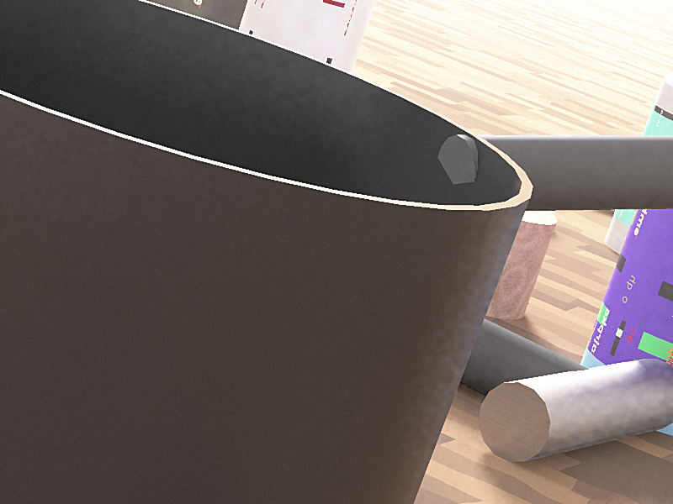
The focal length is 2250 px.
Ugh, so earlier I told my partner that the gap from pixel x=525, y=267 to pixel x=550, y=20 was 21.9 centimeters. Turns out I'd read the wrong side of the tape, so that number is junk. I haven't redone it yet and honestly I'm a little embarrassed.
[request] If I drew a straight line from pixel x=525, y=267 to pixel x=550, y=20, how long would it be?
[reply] Approximately 119.3 centimeters
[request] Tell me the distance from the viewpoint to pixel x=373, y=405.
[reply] Approximately 53.7 centimeters
